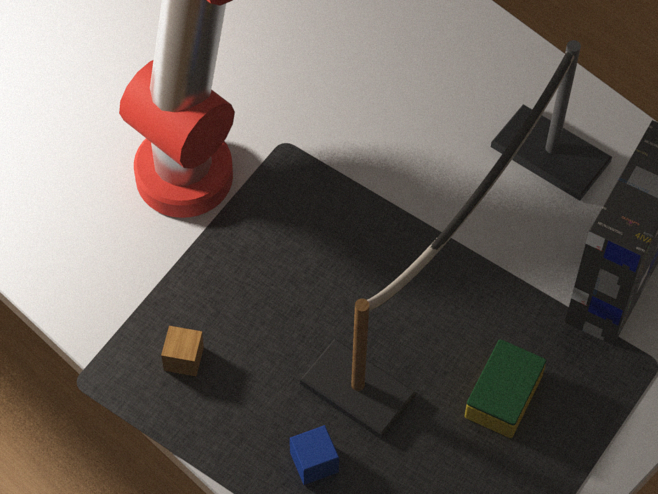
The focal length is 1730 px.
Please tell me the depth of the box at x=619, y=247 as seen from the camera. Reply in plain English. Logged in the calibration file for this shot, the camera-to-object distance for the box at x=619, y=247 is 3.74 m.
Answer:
The distance from the camera to the box at x=619, y=247 is 3.74 m.
